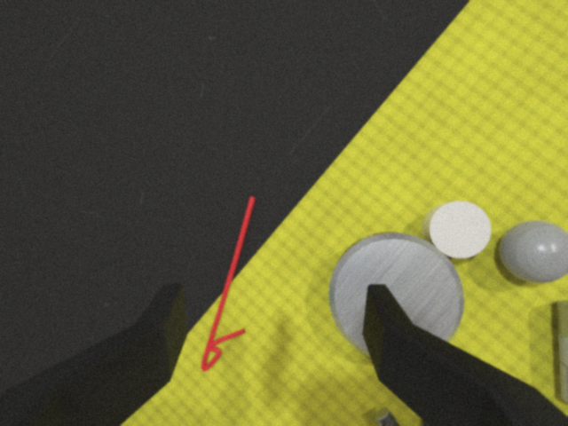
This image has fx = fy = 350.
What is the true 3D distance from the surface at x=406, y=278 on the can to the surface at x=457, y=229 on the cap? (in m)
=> around 0.047 meters
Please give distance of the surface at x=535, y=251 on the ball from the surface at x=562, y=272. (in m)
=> around 0.019 meters
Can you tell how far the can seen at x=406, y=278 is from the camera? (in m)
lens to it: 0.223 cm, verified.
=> 0.223 cm can't be right. It looks like about 0.223 meters.
